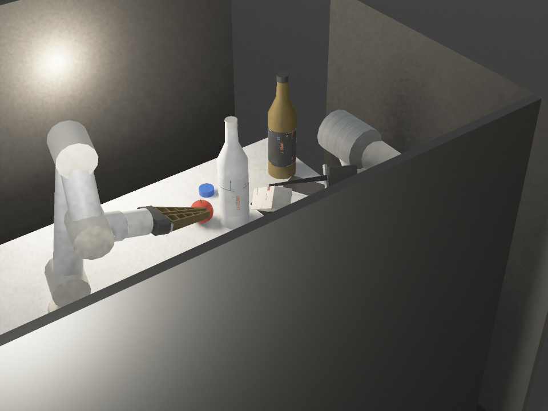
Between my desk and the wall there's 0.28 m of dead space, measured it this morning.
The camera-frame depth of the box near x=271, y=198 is 1.8 m.
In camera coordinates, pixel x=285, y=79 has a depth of 2.2 m.
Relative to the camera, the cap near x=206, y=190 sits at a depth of 2.3 m.
